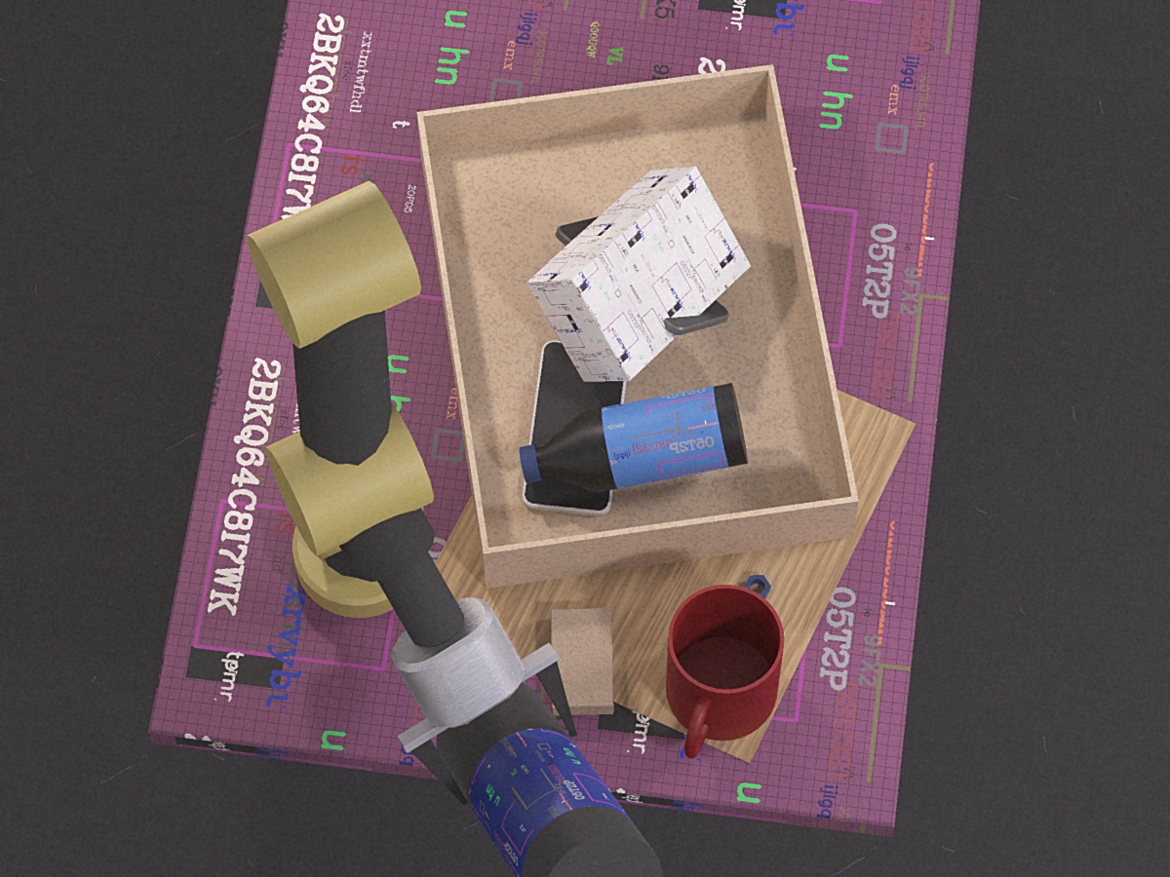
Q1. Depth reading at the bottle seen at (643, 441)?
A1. 2.94 m.

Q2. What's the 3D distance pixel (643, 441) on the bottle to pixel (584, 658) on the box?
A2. 0.18 m.

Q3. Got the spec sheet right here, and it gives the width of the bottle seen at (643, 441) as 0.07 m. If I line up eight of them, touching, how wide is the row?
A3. 0.56 m.

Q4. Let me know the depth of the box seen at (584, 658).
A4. 3.09 m.

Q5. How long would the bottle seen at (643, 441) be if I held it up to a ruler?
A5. 0.19 m.

